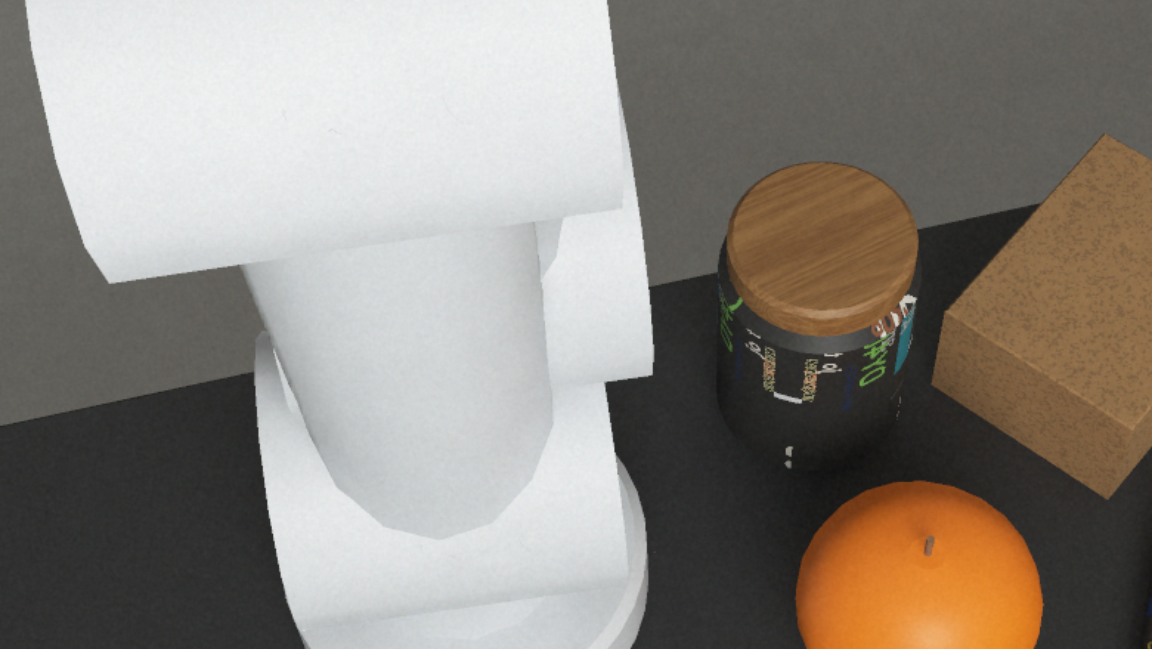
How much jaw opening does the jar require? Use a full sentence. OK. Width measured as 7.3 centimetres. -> Edge to edge, the jar spans 7.3 centimetres.
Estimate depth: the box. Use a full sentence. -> Measured from the camera, the box is 83.9 centimetres away.
